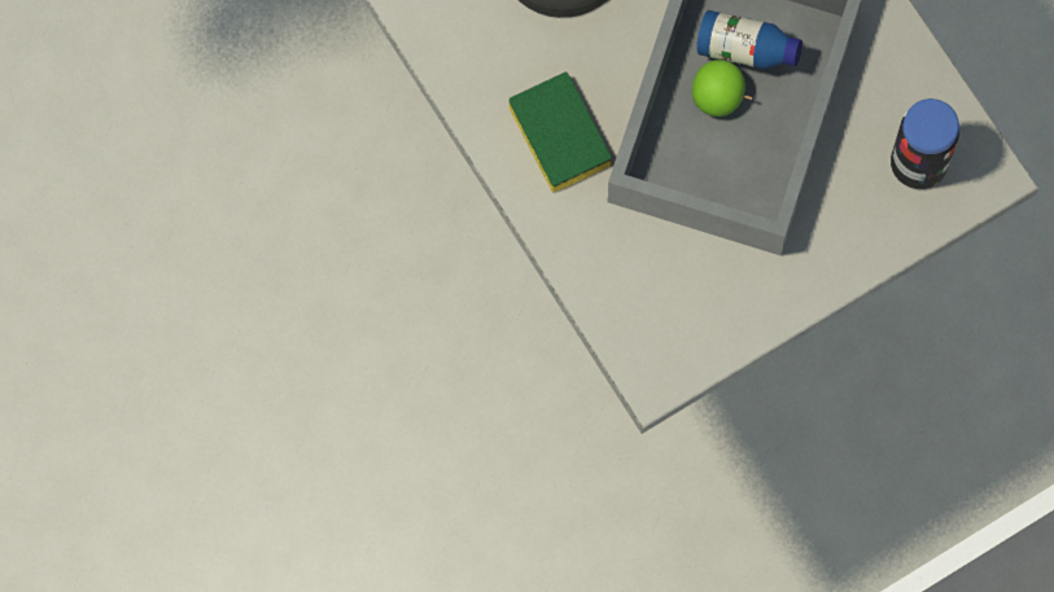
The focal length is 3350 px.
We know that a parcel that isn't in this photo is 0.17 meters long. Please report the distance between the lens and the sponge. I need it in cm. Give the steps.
Actual span ~ 11.8 cm
Endpoints: (536, 85), (583, 178)
Span in pixels = sqrt((583 - 536)**2 + (178 - 85)**2) = 104 px
Depth = focal length * actual span / span in pixels = 3350 * 11.8 / 104 = 380.1 cm
